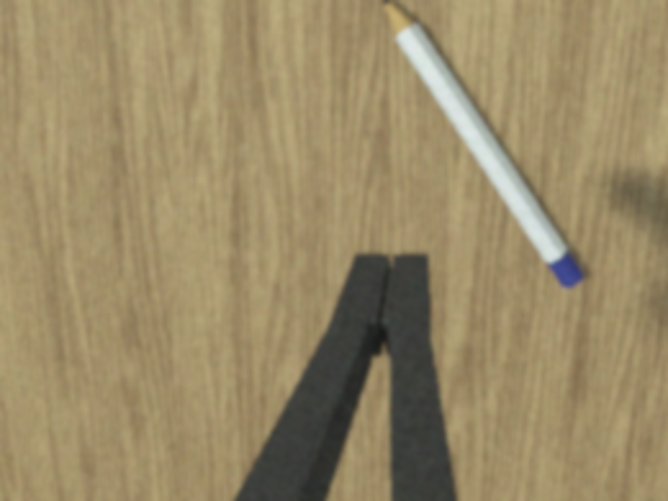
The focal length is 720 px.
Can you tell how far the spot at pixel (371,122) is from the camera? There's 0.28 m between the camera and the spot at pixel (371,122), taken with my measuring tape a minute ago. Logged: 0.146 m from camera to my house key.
It's 0.28 m, as stated.
